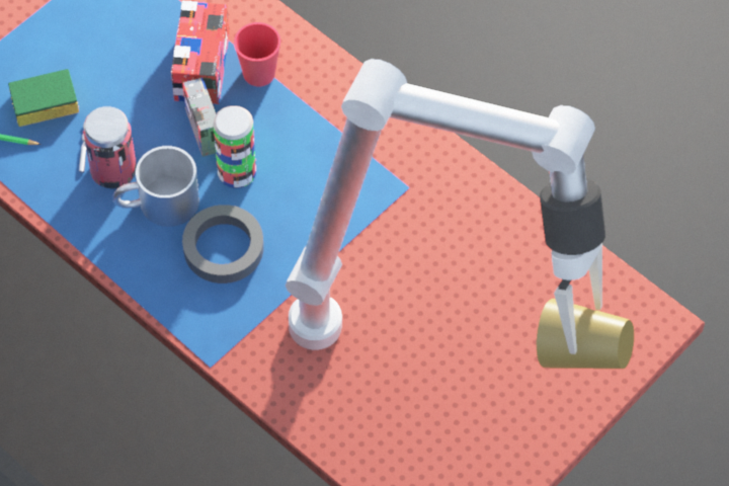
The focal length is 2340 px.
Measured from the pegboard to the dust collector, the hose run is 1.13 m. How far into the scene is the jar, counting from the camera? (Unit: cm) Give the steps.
Physical size ~ 6.1 cm
Endpoints: (87, 151), (132, 143)
Size in pixels = sqrt((132 - 87)**2 + (151 - 143)**2) = 46 px
Distance from the camera = focal length * physical size / size in pixels = 2340 * 6.1 / 46 = 310.3 cm
